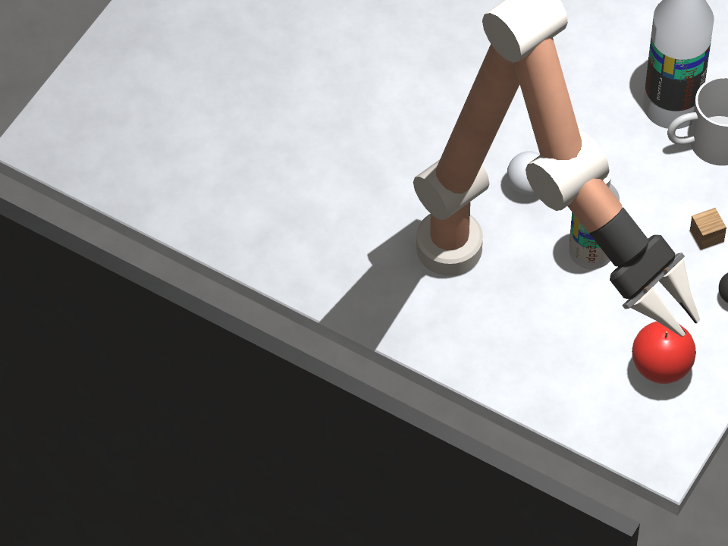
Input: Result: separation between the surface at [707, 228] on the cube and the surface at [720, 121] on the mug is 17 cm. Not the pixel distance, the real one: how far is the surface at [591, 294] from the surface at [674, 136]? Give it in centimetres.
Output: 22 cm
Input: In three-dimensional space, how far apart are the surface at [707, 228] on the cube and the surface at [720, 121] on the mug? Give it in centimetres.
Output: 17 cm
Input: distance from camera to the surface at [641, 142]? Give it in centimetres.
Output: 361 cm
